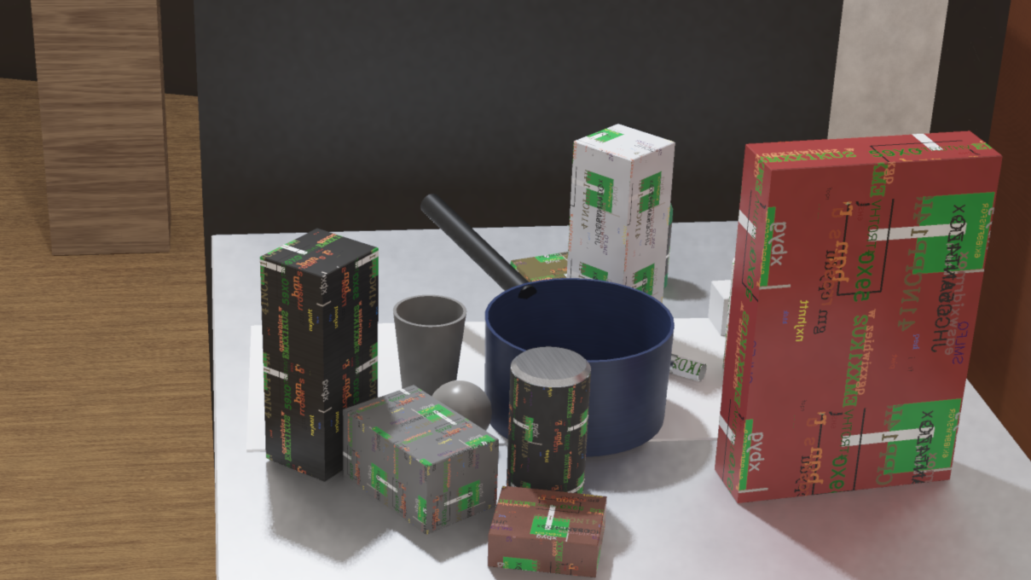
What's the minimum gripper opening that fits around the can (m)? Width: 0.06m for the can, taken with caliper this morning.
0.06m, going by the figure you gave.
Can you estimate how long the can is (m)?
0.11m.
